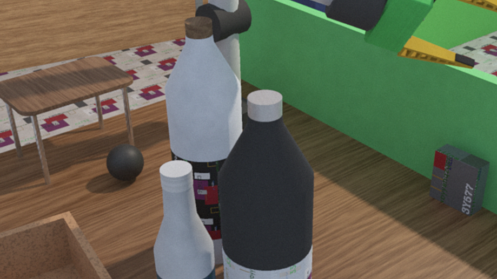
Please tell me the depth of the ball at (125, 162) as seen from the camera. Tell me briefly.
Roughly 100.3 centimeters.
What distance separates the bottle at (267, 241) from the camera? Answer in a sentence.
The camera is 60.3 centimeters from the bottle at (267, 241).
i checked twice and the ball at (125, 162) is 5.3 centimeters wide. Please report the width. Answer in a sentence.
That's given as 5.3 centimeters.
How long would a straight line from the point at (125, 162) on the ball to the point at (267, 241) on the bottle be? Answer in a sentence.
I get 44.5 centimeters.
